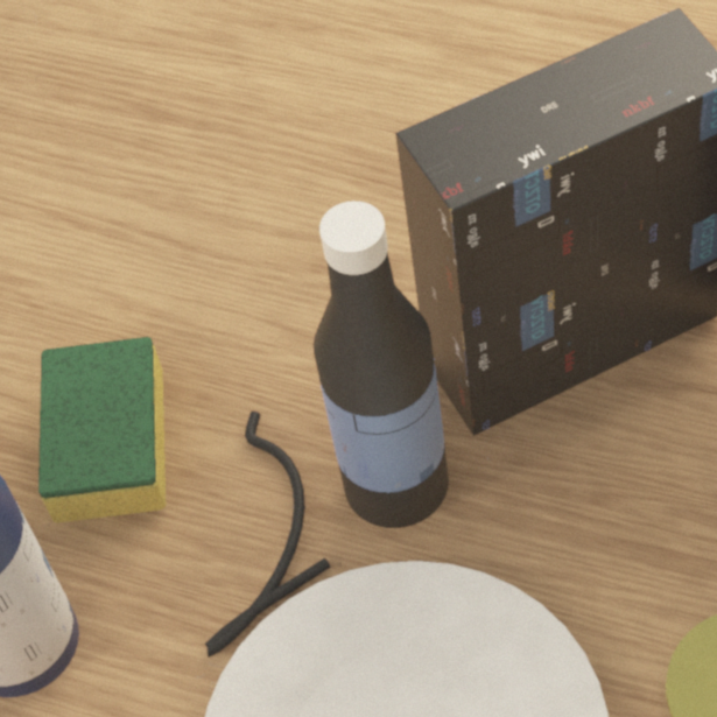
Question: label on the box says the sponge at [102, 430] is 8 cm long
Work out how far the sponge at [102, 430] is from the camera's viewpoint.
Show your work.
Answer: Actual span ≈ 8.0 cm (your figure)
Edge pixels: (98, 343), (102, 516)
Span in the image = sqrt((102 - 98)^2 + (516 - 343)^2) = 173 px
Focal length ≈ 1810 px
Depth = focal length * actual span / span in the image = 1810 * 8.0 / 173 = 83.7 cm
